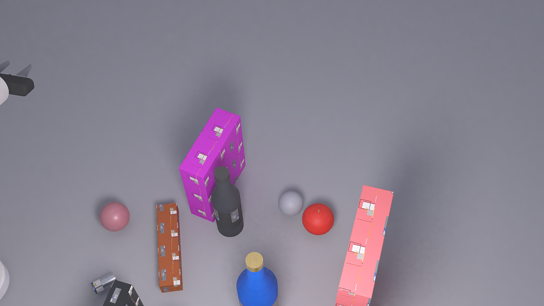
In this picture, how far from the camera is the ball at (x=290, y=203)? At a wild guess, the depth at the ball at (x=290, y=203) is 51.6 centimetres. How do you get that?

Physical size ≈ 5.5 cm
Edges: (278, 203), (303, 203)
Size in the image = 303 − 278 = 25 px
Focal length ≈ 660 px
Depth = focal length × physical size / size in the image = 660 × 5.5 / 25 = 145.2 cm
